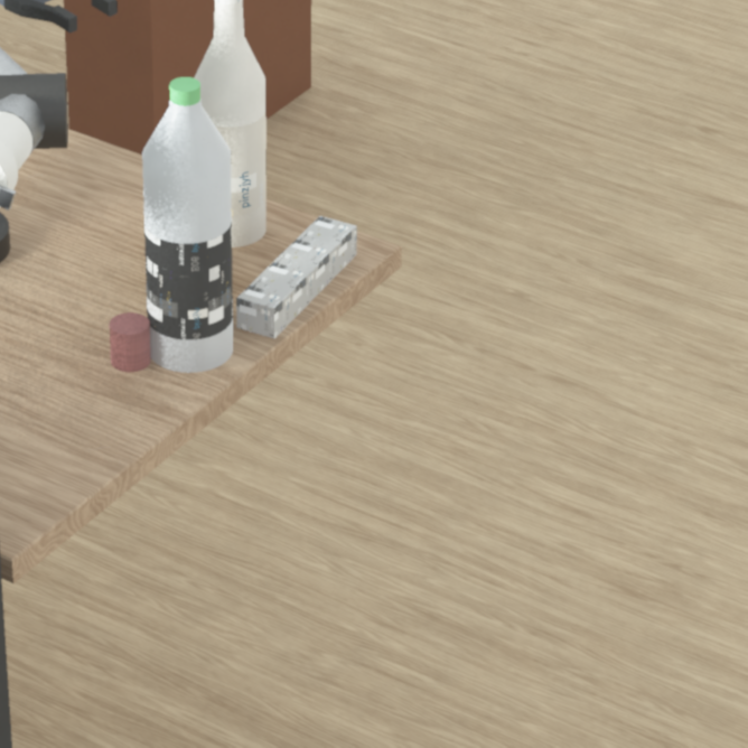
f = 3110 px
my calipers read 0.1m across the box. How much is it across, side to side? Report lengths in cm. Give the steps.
Physical size = 10.0 cm (given)
Answer: 10.0 cm
